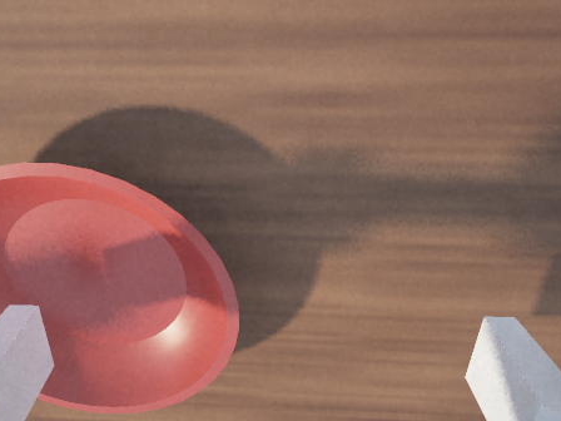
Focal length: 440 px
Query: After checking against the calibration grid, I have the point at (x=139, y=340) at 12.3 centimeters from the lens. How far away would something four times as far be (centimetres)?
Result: It works out to 49.2 centimeters.
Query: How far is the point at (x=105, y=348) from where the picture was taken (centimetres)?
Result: It's 12.4 centimeters away.
